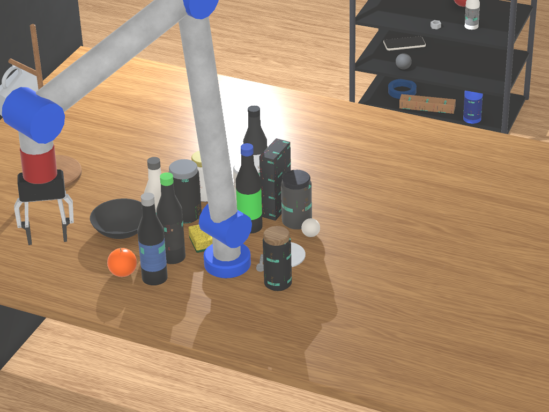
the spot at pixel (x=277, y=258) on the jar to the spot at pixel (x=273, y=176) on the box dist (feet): 1
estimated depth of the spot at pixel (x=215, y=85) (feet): 11
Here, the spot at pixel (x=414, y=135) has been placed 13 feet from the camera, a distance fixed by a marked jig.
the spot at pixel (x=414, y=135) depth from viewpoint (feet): 13
